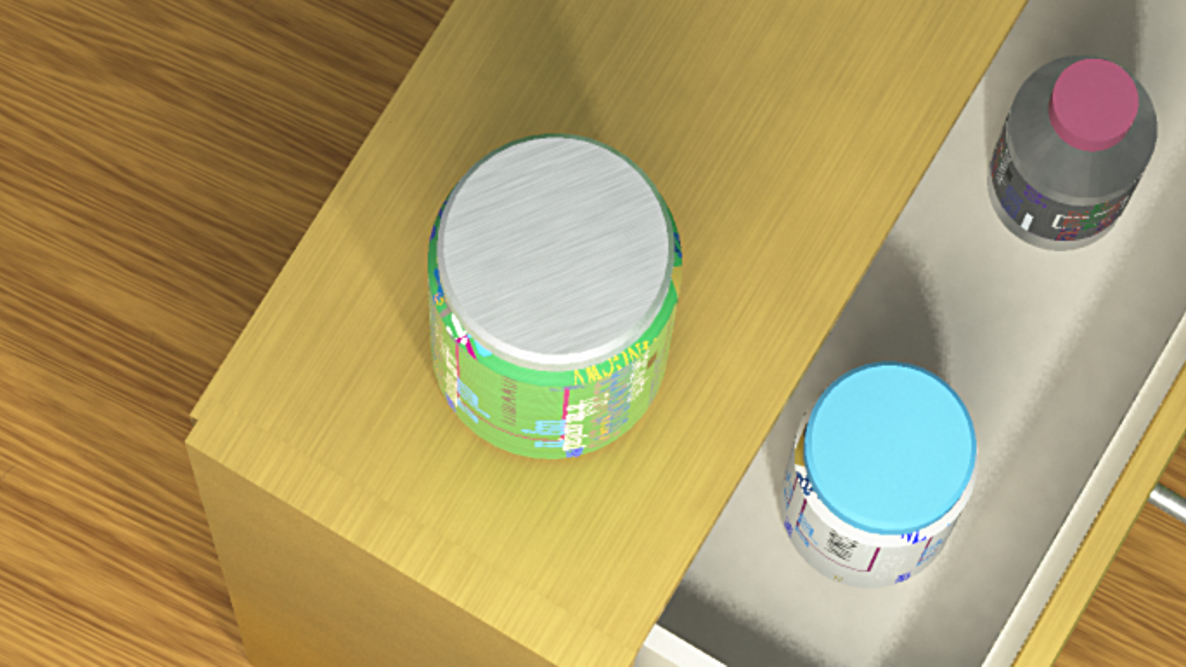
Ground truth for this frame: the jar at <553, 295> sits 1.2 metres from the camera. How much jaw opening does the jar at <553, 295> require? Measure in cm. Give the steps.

Depth ≈ 120.0 cm (from the question)
Opposite edges: (430, 296), (677, 296)
Size in pixels = 677 - 430 = 247 px
Focal length ≈ 4590 px
True size = depth · size in pixels / focal length = 120.0 · 247 / 4590 = 6.5 cm
